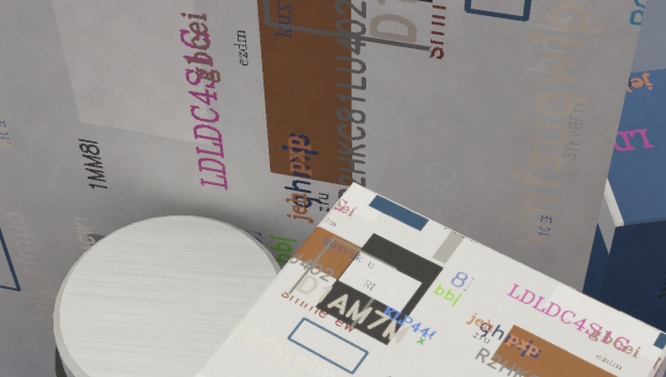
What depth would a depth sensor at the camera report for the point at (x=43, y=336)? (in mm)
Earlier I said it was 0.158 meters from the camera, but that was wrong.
Around 446 mm
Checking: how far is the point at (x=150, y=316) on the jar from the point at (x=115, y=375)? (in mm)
Around 19 mm
